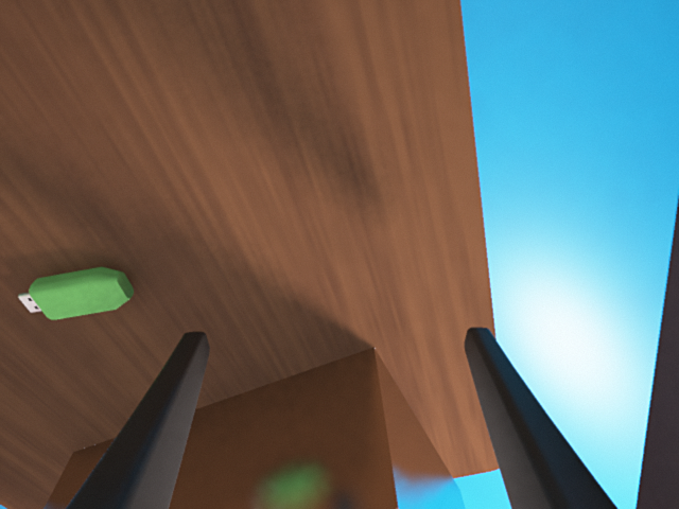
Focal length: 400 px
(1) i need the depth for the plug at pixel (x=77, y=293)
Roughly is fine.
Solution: around 0.13 metres
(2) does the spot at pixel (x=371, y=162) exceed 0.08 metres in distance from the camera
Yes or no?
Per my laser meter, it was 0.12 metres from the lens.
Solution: yes
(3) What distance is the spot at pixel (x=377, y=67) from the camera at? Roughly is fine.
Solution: around 0.11 metres
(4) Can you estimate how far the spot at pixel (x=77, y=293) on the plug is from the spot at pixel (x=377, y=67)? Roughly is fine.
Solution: around 0.12 metres
